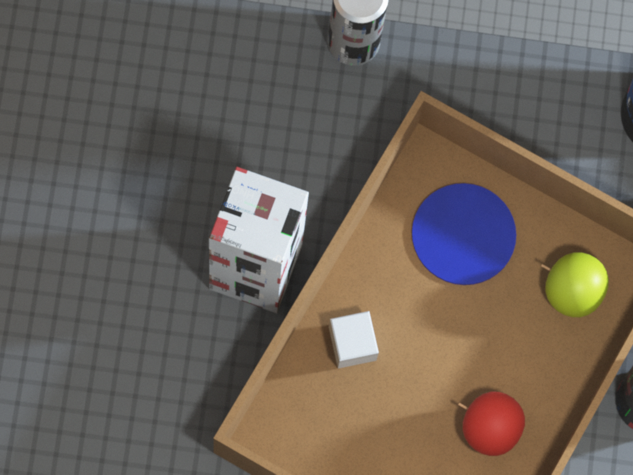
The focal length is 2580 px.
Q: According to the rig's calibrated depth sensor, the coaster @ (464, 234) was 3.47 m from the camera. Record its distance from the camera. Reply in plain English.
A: The coaster @ (464, 234) has a depth from the camera of 3.47 m.
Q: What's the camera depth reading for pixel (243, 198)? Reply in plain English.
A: Relative to the camera, pixel (243, 198) sits at a depth of 3.21 m.
